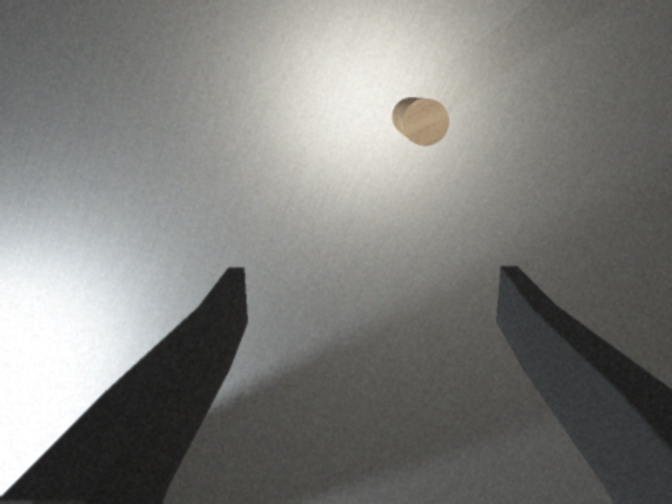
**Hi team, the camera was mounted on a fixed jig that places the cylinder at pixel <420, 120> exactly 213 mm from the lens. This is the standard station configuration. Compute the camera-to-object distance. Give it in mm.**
213 mm.

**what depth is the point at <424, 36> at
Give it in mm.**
~257 mm.

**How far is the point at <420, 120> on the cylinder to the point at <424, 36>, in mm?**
~65 mm.

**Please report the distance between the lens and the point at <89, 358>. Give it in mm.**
~301 mm.

